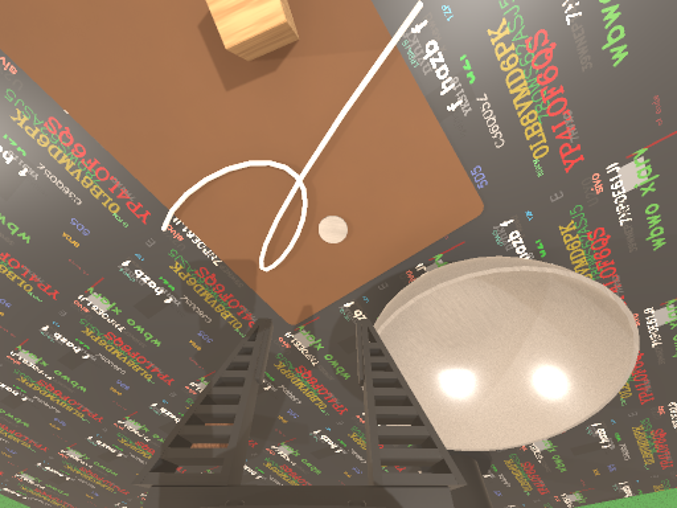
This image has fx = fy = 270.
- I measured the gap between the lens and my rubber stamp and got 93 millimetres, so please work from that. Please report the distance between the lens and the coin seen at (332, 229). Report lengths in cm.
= 22.3
